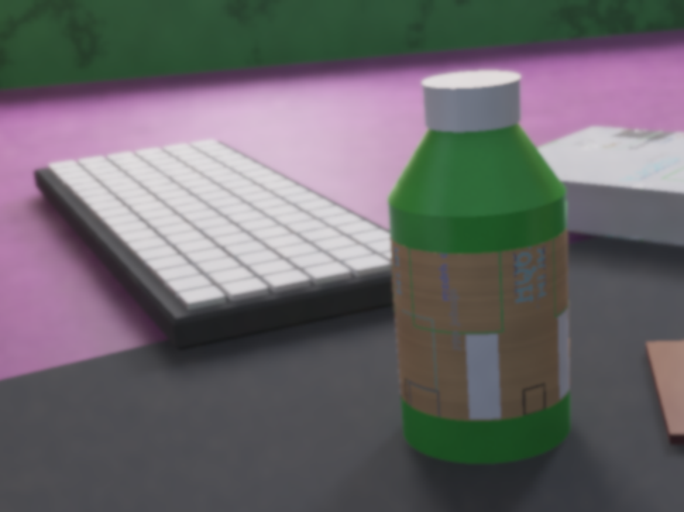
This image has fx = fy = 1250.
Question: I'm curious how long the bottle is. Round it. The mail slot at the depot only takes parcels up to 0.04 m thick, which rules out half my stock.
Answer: 0.12 m

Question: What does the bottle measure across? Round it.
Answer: 0.05 m

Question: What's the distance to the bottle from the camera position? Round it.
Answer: 0.37 m

